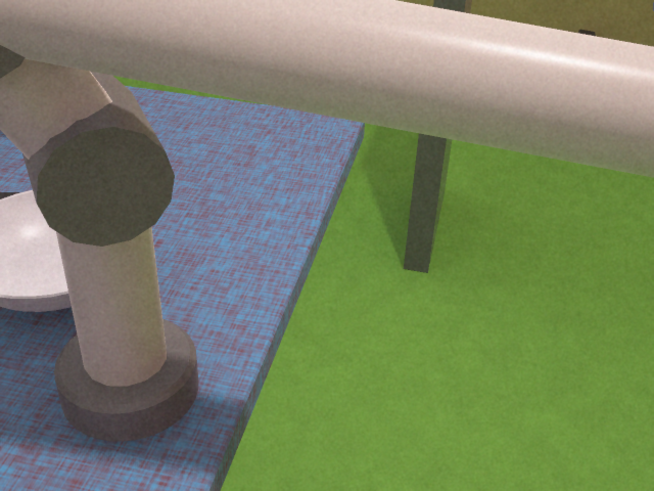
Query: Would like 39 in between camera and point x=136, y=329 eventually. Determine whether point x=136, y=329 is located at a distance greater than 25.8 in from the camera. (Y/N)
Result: N
